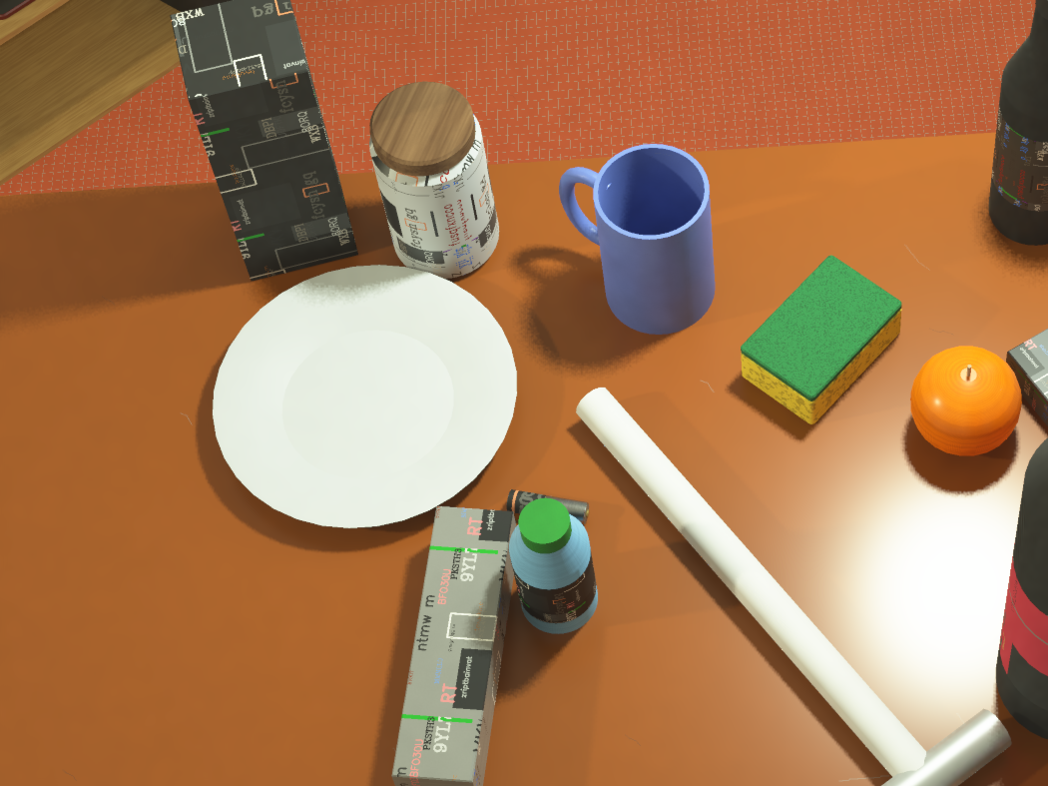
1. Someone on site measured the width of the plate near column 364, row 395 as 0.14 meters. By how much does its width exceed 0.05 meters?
0.09 meters
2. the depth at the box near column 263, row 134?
1.13 meters
